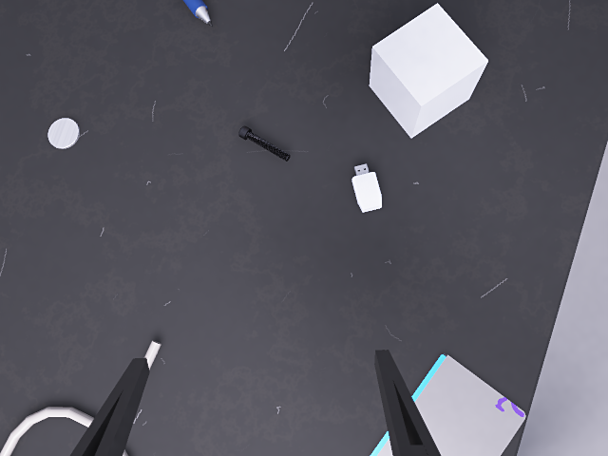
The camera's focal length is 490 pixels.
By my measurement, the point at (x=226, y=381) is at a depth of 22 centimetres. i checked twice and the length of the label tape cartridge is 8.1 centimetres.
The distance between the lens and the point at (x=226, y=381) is 22 centimetres.
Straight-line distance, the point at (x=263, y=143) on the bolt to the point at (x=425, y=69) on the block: 8.1 centimetres.
